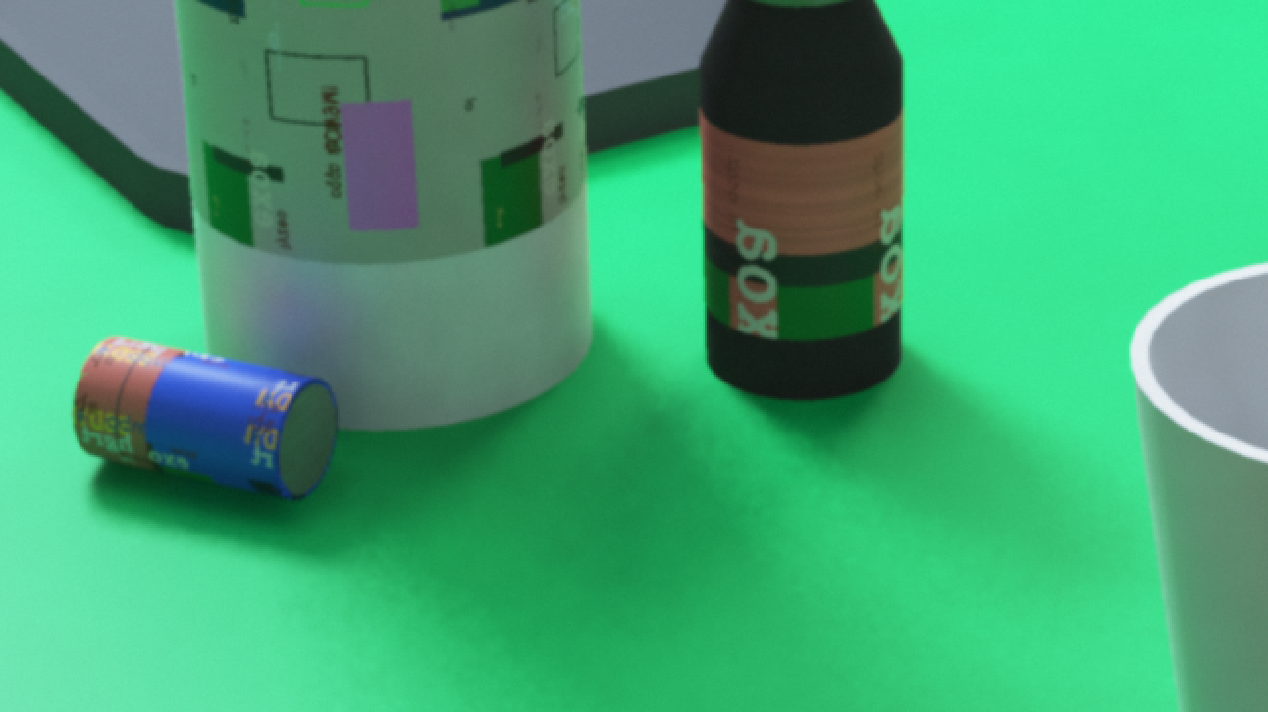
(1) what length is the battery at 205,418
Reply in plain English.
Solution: Roughly 5.6 cm at its longest.
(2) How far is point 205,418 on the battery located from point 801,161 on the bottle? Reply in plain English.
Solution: Looks like 13.6 cm.
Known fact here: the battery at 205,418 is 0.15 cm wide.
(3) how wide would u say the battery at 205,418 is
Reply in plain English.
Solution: 0.15 cm can't be right. It looks like about 2.5 cm.
